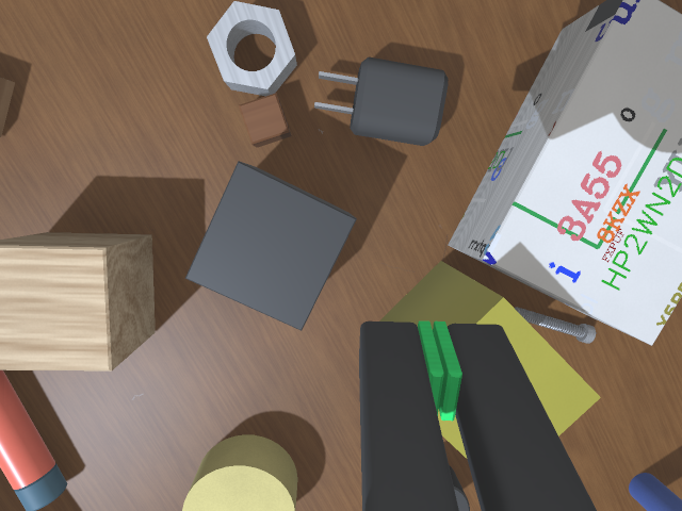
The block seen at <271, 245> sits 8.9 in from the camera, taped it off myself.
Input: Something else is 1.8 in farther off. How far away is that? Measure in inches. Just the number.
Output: 10.7
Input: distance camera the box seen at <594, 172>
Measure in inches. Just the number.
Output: 9
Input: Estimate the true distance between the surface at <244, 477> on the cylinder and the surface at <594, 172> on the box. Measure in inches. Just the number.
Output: 10.5
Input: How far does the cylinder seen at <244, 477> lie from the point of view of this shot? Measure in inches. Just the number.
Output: 10.9
